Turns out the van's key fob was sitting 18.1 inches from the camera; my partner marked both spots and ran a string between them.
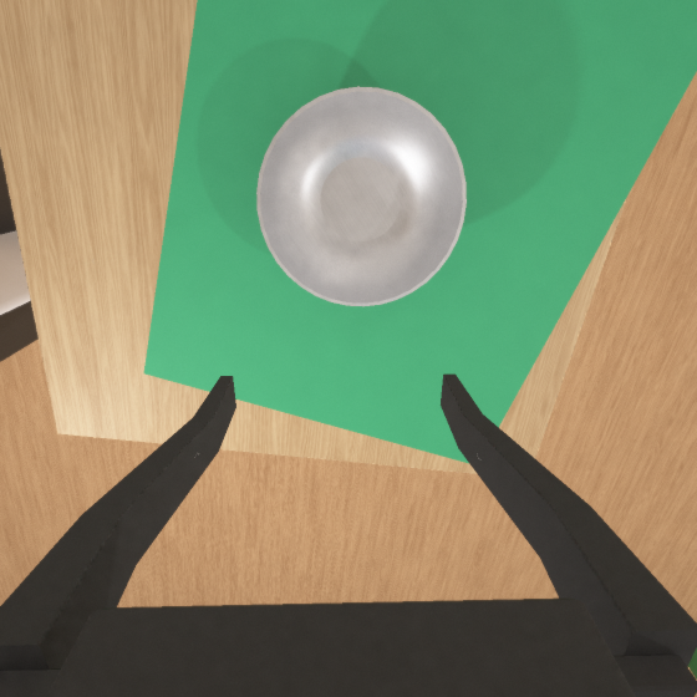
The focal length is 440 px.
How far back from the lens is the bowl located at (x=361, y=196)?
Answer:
The distance from the camera to the bowl located at (x=361, y=196) is 15.7 inches.
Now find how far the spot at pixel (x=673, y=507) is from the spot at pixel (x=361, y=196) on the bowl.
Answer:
As the crow flies, the spot at pixel (x=361, y=196) on the bowl to the spot at pixel (x=673, y=507) is 73.7 inches.
